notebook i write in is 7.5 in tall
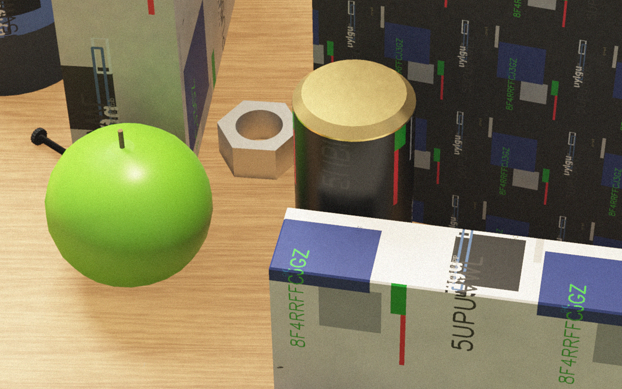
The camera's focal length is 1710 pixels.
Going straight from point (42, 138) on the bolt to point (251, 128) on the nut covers 4.4 in.
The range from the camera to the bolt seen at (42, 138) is 35.6 in.
